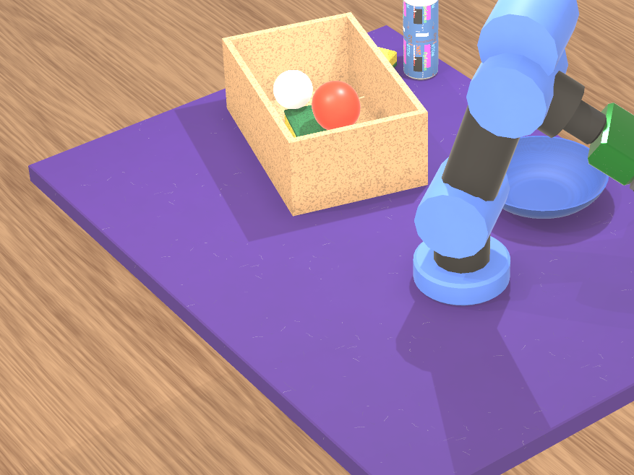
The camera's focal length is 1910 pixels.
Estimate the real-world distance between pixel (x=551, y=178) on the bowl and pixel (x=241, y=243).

1.5 ft

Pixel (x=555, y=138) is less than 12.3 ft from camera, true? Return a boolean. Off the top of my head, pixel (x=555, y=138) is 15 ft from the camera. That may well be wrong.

true

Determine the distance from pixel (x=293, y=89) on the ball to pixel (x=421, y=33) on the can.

0.8 ft

